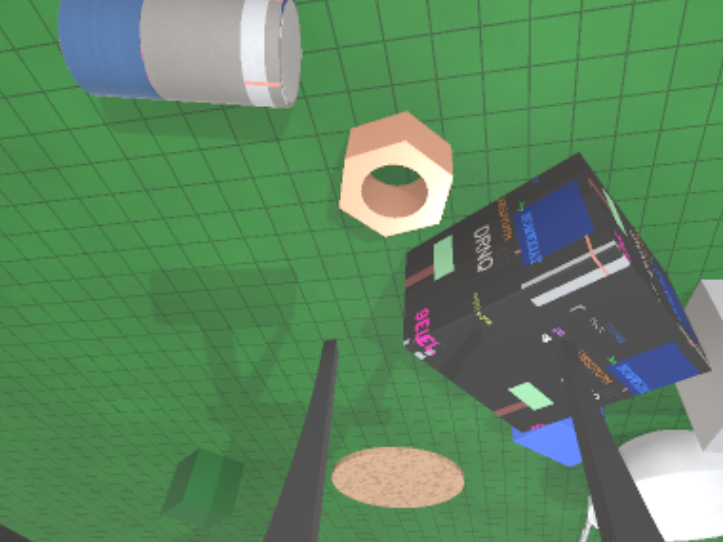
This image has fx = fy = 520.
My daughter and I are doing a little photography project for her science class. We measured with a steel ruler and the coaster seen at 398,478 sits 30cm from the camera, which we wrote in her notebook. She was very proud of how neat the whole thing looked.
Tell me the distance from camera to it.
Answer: 30cm
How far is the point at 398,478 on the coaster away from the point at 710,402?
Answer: 17.8cm
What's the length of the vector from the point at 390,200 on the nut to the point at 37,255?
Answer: 13.1cm
